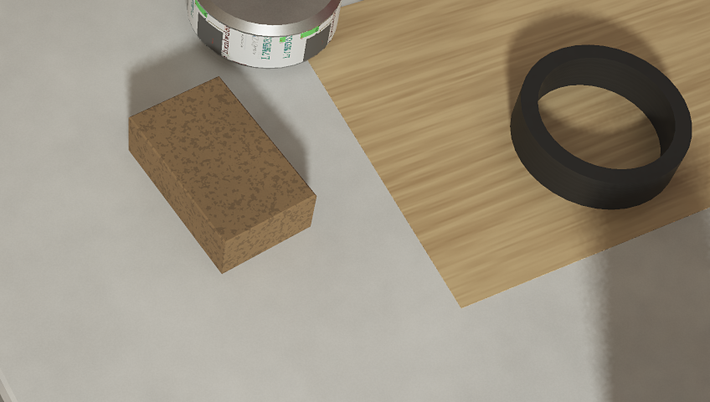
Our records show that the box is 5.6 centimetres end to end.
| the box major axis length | 5.6 centimetres |
